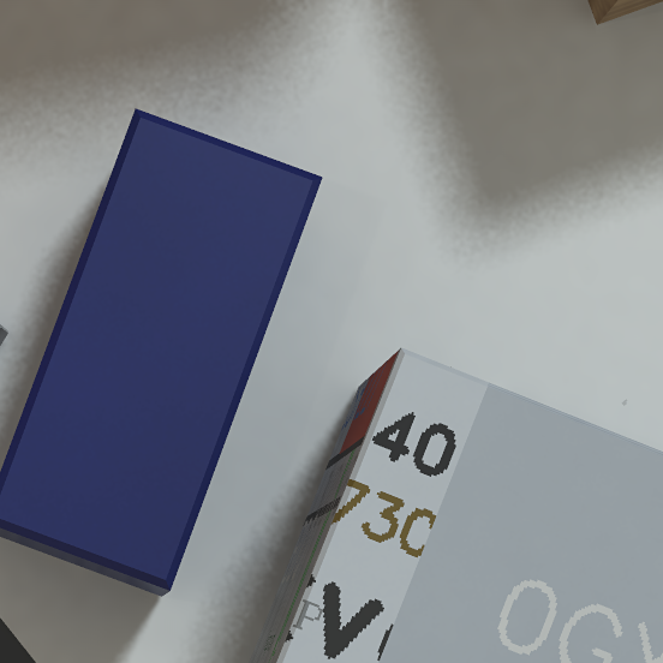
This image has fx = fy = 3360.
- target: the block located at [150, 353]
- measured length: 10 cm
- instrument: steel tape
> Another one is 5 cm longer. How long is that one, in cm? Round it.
15
